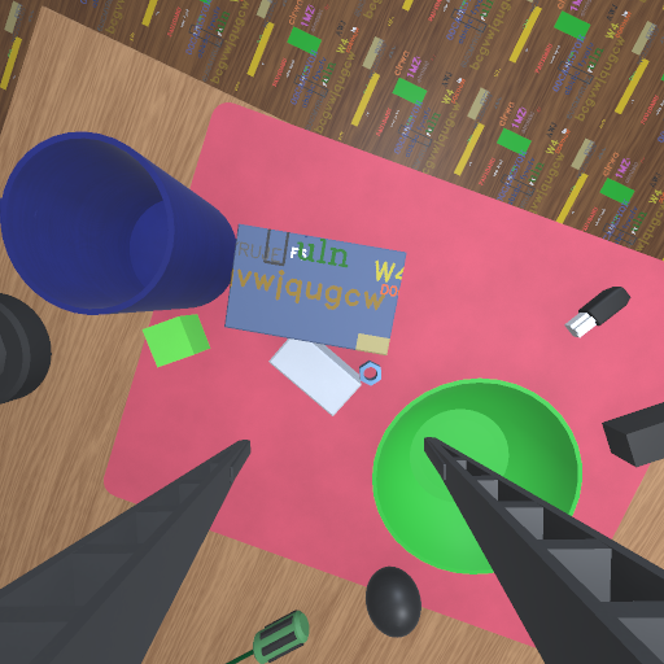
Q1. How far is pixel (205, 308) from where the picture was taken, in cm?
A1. The distance from the camera to pixel (205, 308) is 25.6 cm.

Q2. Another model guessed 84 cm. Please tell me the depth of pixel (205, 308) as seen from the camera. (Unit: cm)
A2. Pixel (205, 308) has a depth from the camera of 25.6 cm.

